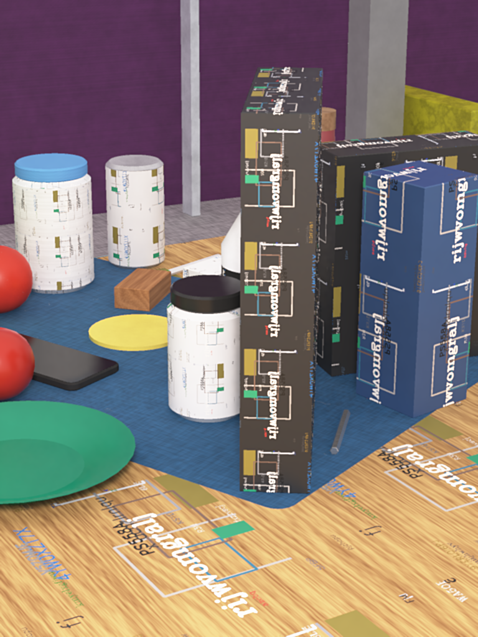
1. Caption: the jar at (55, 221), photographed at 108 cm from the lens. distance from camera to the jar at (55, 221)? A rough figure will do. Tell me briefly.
108 cm, going by the figure you gave.
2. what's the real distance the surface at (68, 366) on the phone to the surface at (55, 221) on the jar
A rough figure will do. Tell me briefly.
18 cm
